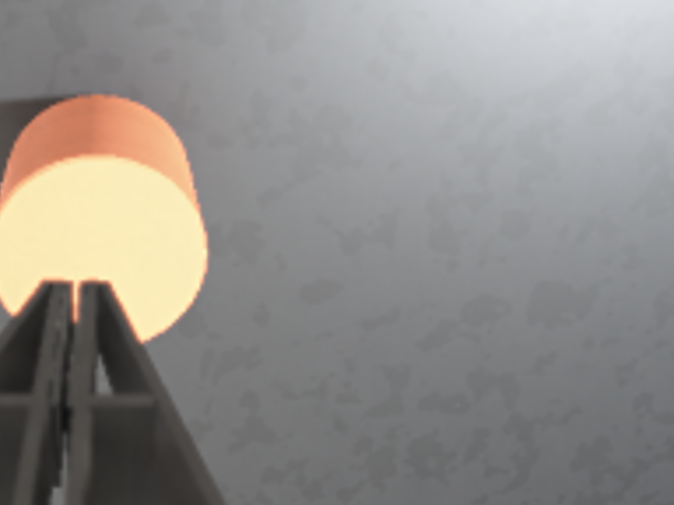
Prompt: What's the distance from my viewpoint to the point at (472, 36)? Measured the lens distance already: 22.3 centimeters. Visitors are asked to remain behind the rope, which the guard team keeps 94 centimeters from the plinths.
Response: 22.3 centimeters

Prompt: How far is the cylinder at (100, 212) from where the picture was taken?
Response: ~17.5 centimeters

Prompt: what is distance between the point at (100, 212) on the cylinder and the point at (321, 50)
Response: ~7.3 centimeters

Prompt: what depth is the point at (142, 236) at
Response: ~18 centimeters

